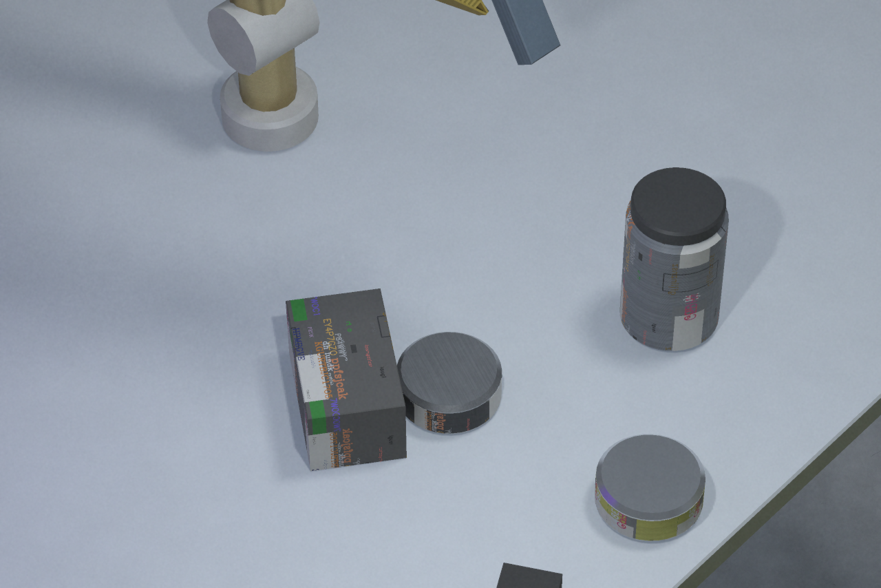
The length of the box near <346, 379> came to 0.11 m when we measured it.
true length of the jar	0.12 m.
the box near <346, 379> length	0.11 m.
